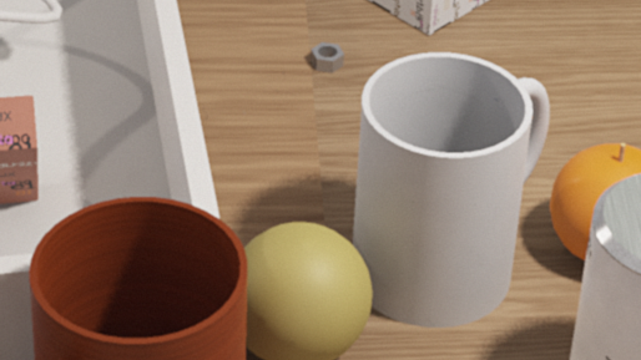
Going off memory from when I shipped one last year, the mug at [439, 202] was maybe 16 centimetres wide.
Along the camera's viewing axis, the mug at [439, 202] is 92 centimetres out.
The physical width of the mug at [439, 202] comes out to 8 centimetres.
